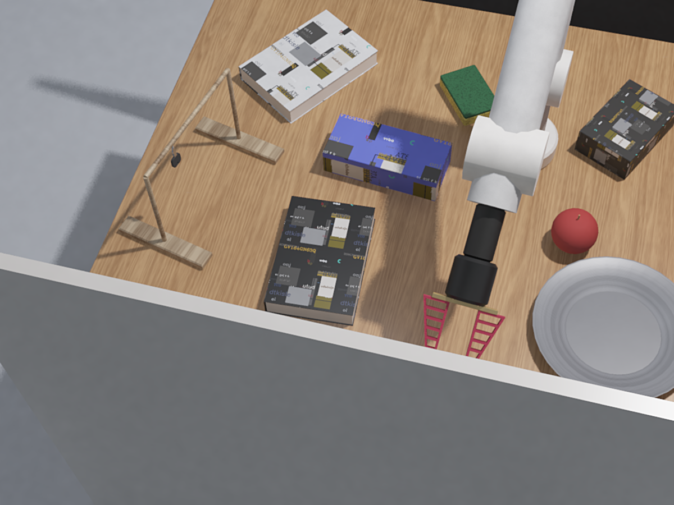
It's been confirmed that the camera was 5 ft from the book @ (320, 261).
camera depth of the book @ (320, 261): 5 ft
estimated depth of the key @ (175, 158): 5 ft
